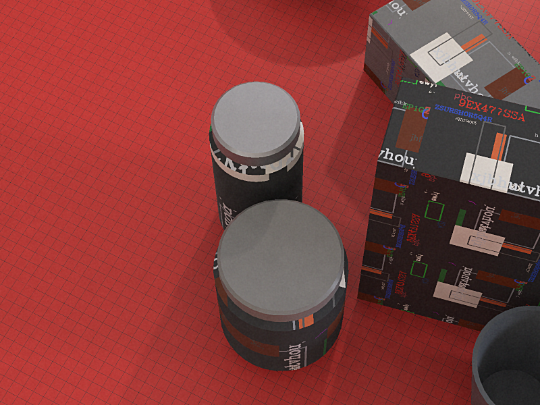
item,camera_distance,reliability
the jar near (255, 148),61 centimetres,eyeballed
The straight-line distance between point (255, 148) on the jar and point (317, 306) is 10.4 centimetres.
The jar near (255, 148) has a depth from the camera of 66.9 centimetres.
